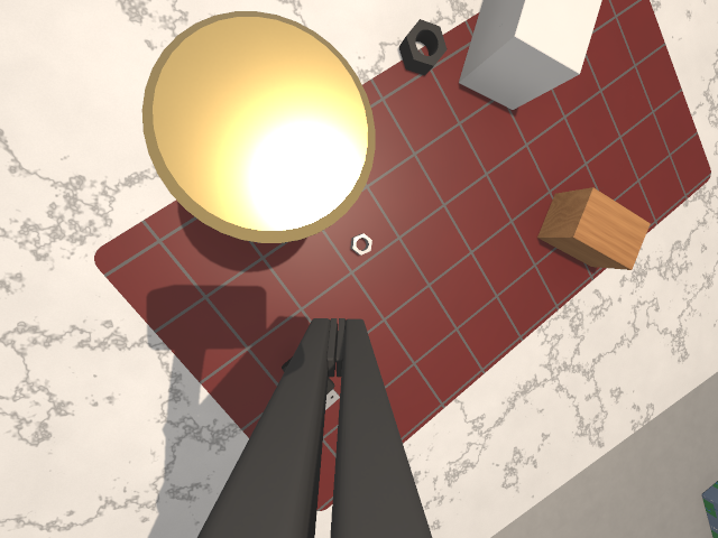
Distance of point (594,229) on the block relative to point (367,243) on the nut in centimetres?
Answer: roughly 16.5 cm
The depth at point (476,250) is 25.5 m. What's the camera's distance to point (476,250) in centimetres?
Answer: About 25.5 cm, going by the photo. Is 25.5 m a typo?
